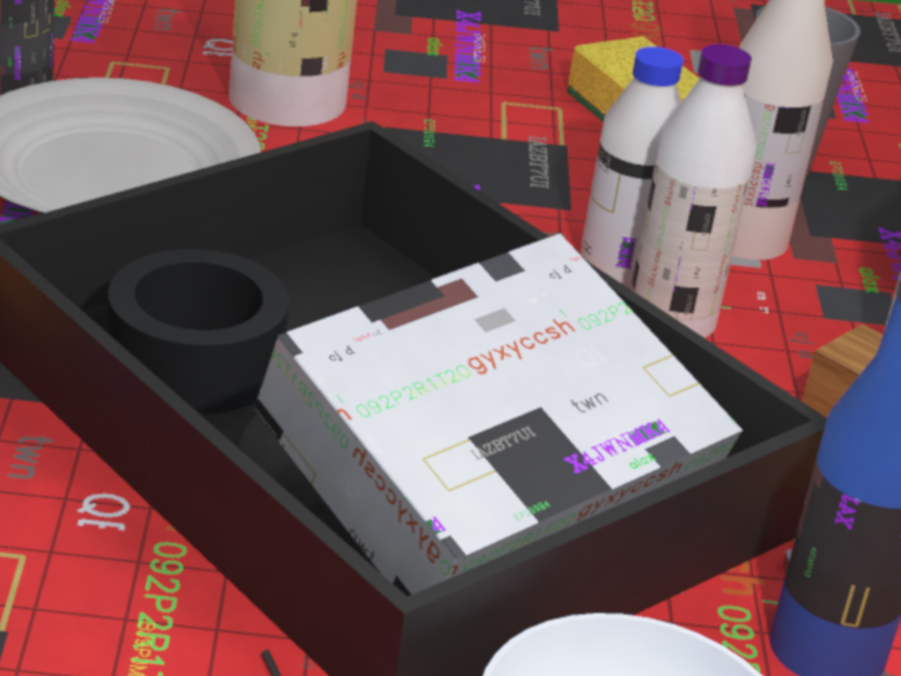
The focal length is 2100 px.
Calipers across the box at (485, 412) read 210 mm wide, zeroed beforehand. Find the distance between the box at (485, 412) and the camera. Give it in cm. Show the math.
Physical size = 21.0 cm (your figure)
Edges: (309, 480), (651, 332)
Size in the image = √((651 - 309)² + (480 - 332)²) = 373 px
Distance from the camera = focal length · physical size / size in the image = 2100 · 21.0 / 373 = 118.2 cm
